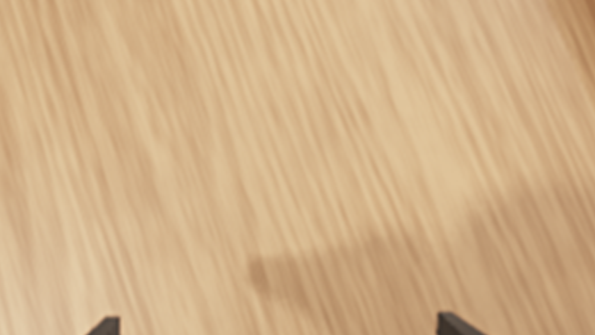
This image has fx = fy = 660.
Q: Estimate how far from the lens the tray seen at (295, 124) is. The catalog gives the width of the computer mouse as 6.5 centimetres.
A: 23.3 centimetres
